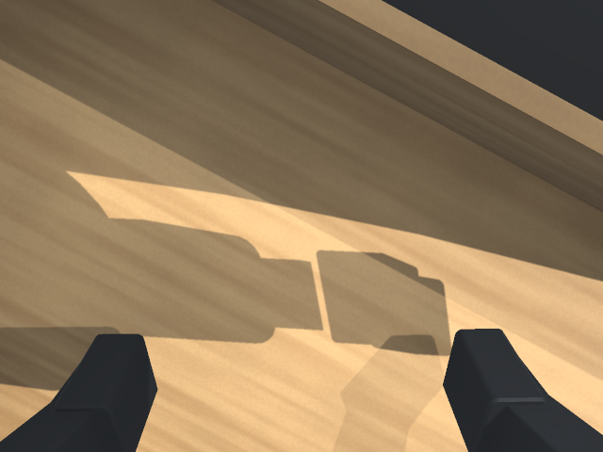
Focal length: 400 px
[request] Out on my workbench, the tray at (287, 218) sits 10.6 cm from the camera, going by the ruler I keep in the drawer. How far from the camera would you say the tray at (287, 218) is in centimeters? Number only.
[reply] 10.6
